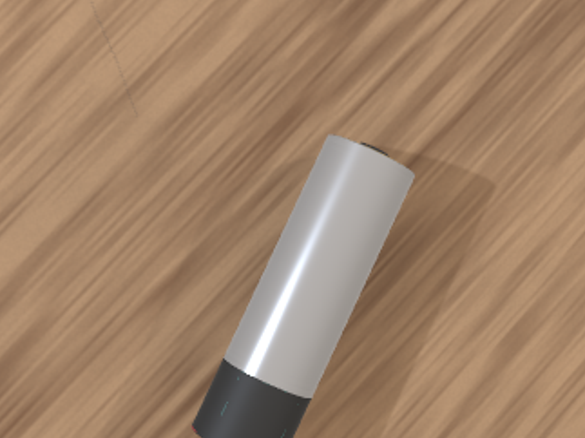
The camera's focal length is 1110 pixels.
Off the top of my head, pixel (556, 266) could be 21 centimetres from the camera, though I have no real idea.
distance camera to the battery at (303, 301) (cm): 23
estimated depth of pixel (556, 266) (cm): 26
